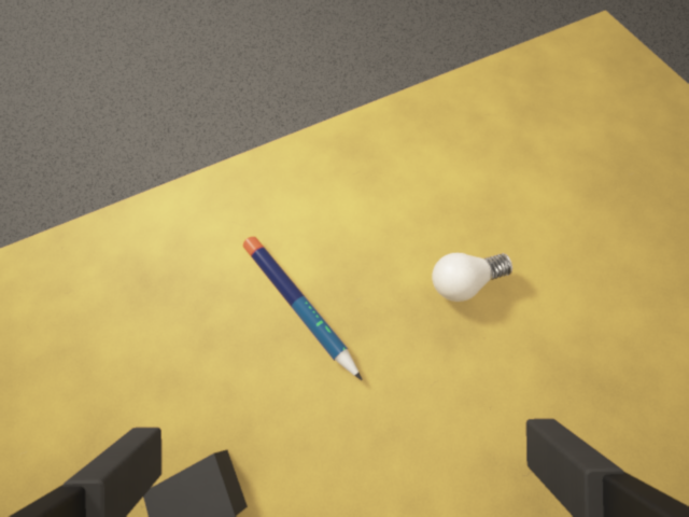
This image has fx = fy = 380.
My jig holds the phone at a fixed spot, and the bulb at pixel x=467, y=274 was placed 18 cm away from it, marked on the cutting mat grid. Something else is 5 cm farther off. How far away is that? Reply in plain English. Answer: It works out to 23 cm.
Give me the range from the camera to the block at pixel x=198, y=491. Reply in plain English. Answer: The block at pixel x=198, y=491 has a depth from the camera of 15.7 cm.
